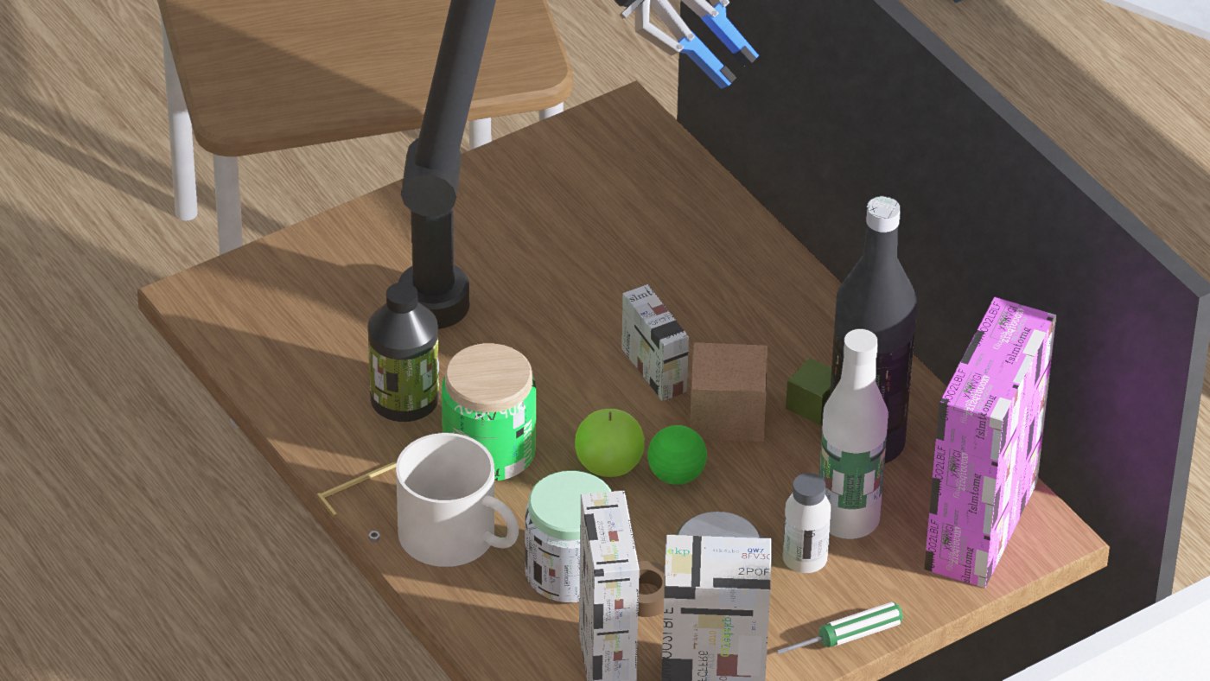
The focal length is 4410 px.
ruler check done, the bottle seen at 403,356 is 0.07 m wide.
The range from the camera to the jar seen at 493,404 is 4.38 m.
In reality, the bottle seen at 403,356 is 0.07 m wide.
